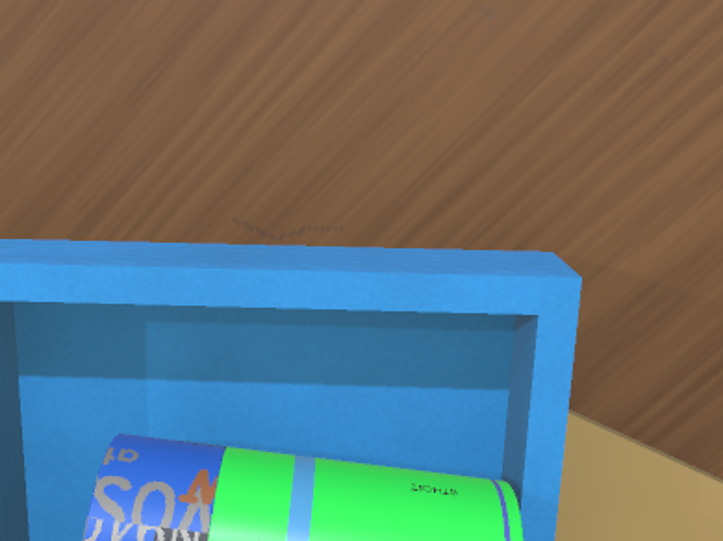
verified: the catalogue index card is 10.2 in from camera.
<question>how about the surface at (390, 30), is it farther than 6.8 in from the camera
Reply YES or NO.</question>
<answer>NO</answer>
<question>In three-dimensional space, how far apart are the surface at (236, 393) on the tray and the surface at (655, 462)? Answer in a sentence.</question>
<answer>I get 2.8 in.</answer>
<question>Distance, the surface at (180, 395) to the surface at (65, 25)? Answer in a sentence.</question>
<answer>They're about 2.4 in apart.</answer>
